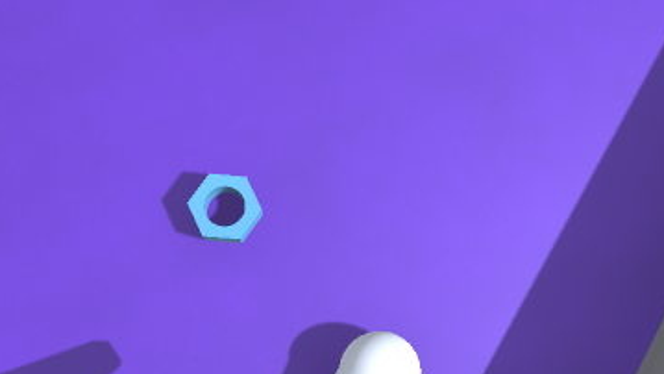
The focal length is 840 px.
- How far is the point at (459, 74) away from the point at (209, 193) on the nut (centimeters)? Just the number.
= 7.6
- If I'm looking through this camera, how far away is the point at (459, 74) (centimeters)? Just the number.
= 23.5
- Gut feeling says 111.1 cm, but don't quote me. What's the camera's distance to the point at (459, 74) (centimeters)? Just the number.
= 23.5
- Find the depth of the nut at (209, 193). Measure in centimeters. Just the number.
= 21.8
